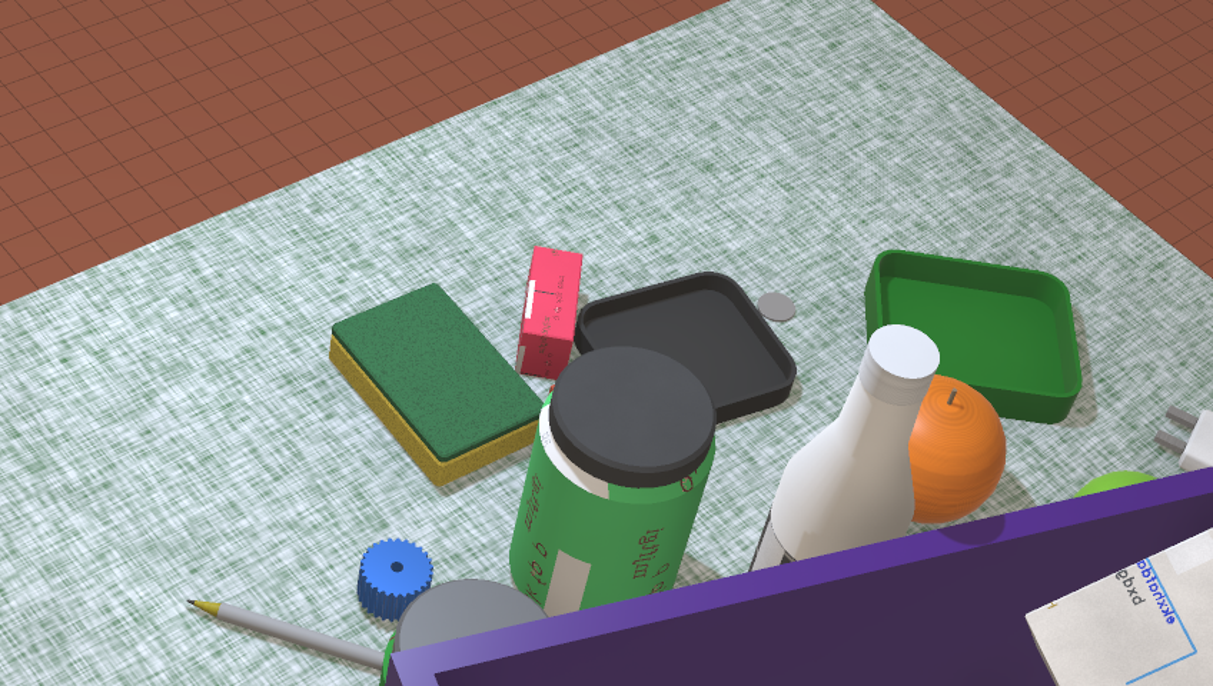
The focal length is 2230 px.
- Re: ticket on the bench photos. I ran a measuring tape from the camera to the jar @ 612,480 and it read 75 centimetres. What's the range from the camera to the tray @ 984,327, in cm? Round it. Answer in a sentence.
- The camera sees the tray @ 984,327 at a depth of 95 centimetres.
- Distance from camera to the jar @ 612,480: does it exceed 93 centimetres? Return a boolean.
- false
